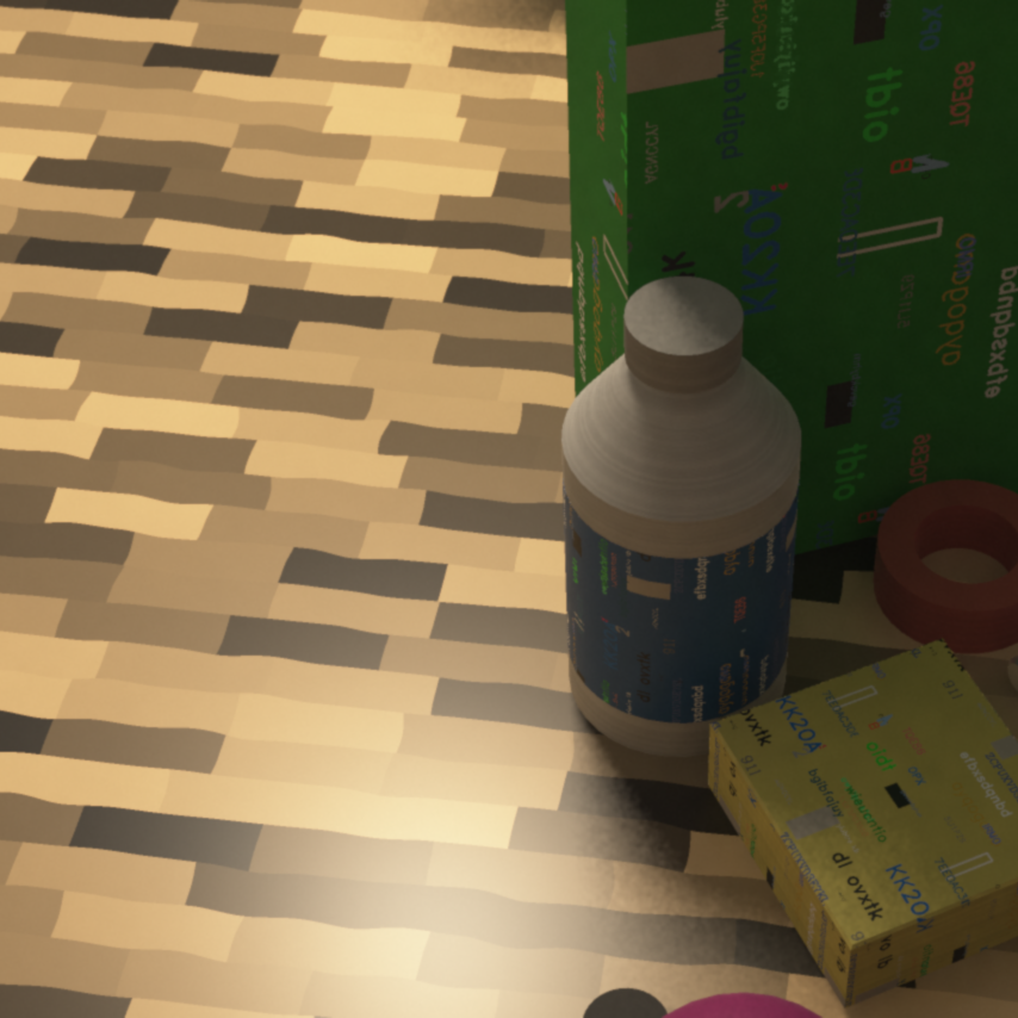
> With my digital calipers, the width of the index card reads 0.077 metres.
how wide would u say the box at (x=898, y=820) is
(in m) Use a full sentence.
The width of the box at (x=898, y=820) is 0.077 metres.
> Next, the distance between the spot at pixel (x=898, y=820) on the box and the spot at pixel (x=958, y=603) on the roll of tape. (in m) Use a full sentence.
The spot at pixel (x=898, y=820) on the box and the spot at pixel (x=958, y=603) on the roll of tape are 0.089 metres apart.
